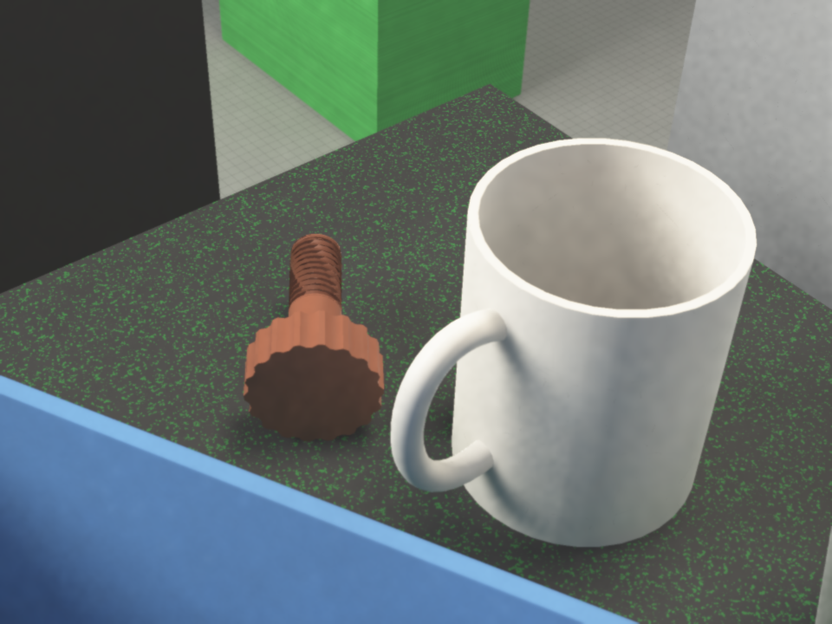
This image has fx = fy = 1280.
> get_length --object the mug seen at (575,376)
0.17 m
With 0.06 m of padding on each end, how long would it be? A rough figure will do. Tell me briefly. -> That comes to 0.29 m.
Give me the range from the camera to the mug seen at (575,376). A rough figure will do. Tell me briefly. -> The mug seen at (575,376) sits 0.47 m from the camera.
